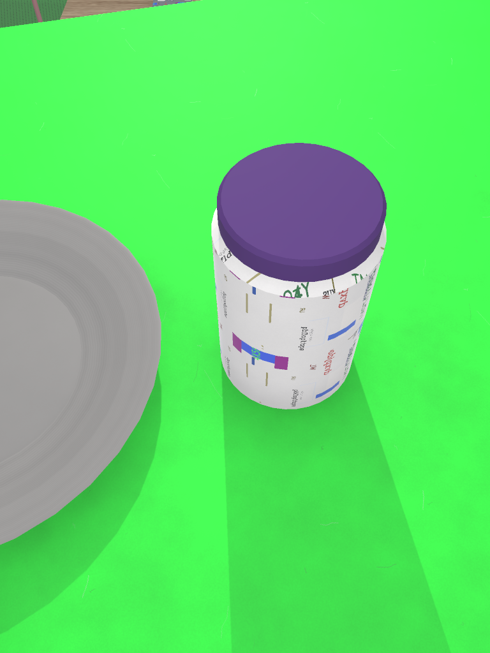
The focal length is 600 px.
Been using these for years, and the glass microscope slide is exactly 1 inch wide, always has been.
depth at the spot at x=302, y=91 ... 21 inches
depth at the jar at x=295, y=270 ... 10 inches
